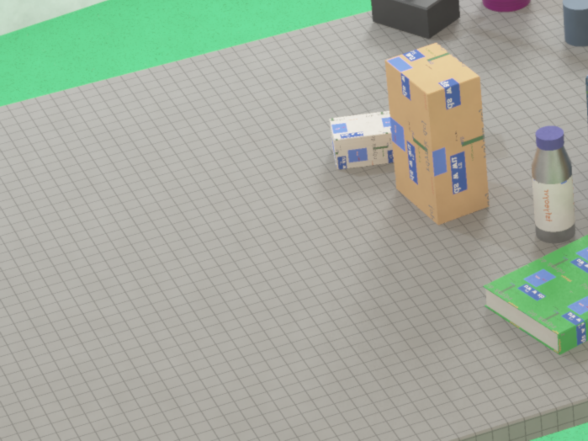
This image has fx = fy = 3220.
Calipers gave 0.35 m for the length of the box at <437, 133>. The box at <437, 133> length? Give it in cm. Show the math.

Physical span ≈ 35.0 cm, as given
No estimate is needed, so the answer is 35.0 cm.
